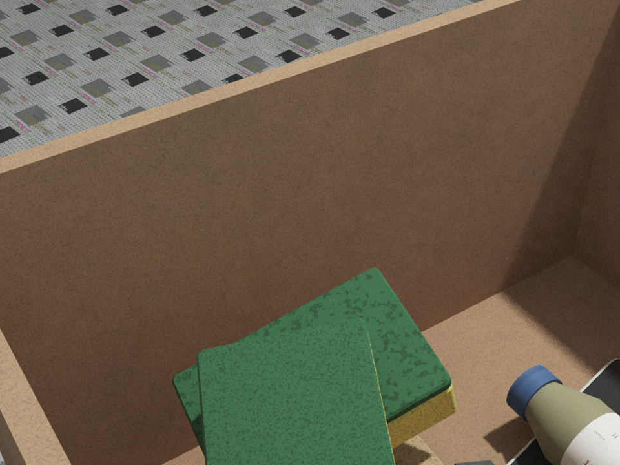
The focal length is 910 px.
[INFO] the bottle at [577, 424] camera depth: 46.1 cm
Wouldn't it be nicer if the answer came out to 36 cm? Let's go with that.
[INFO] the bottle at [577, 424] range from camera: 46.1 cm
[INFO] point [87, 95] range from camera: 207.3 cm
